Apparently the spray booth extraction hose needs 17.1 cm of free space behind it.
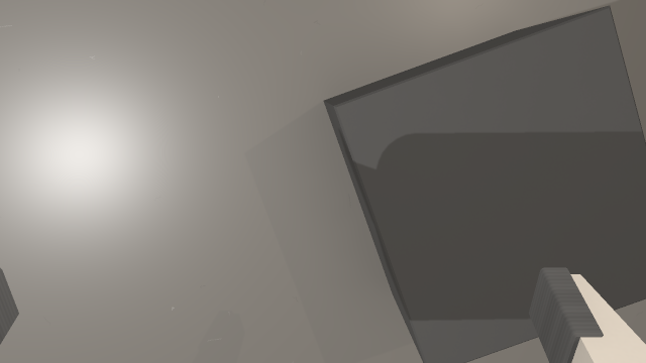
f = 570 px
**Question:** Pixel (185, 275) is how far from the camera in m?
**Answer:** Maybe 0.321 m.

